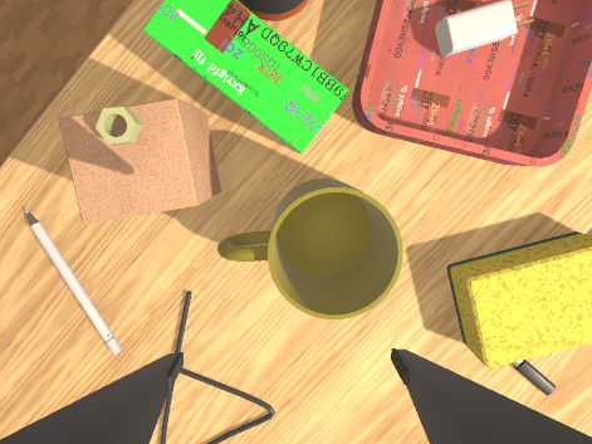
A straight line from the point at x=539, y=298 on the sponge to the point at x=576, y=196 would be 3.7 inches long.
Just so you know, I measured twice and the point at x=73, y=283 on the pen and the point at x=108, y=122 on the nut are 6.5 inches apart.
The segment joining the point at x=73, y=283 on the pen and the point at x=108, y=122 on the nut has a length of 6.5 inches.
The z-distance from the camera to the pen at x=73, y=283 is 12.6 inches.
